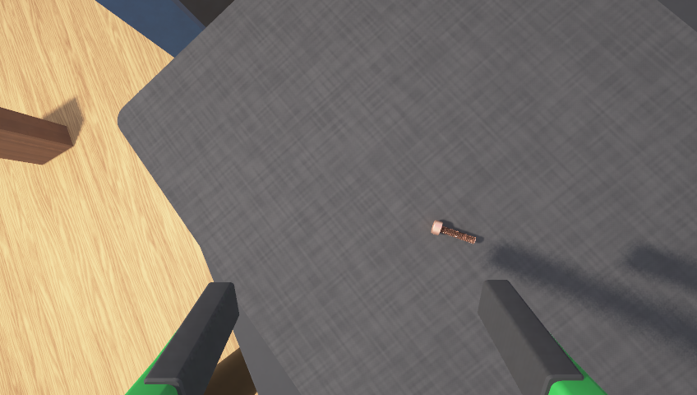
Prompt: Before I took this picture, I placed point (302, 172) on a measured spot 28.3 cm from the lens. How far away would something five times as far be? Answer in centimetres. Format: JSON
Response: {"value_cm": 141.5}

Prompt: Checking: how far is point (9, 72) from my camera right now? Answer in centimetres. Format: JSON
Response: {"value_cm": 175.6}

